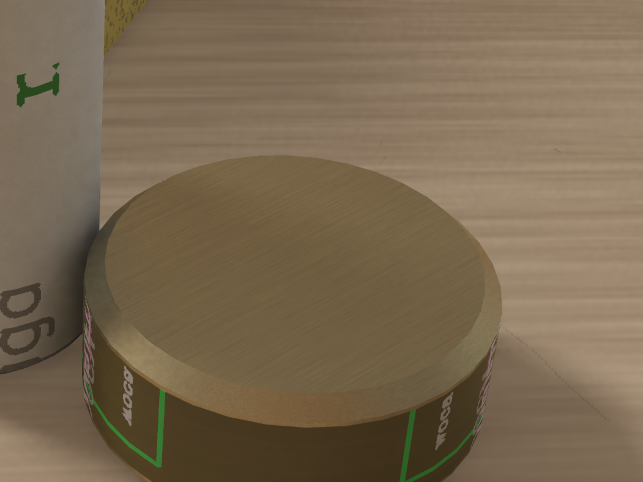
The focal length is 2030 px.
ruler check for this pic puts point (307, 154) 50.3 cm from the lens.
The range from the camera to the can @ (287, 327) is 39.5 cm.
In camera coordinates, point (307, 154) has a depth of 50.3 cm.
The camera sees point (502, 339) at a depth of 45.3 cm.
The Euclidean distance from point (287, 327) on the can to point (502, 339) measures 7.5 cm.
